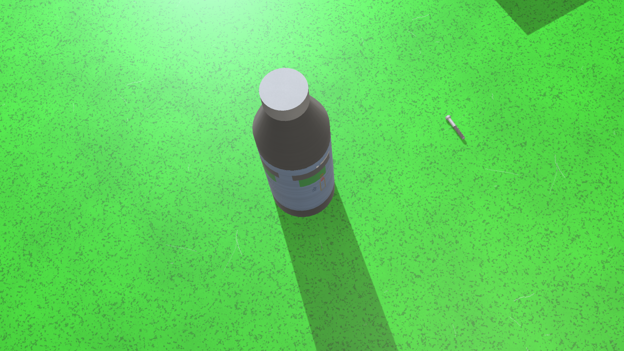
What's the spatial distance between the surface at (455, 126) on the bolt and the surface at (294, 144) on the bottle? 0.185 meters
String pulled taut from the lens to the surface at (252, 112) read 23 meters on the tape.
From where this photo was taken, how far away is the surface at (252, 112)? Roughly 0.559 meters. The 23 meters figure must have the wrong number or unit.
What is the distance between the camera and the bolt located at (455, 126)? 0.537 meters
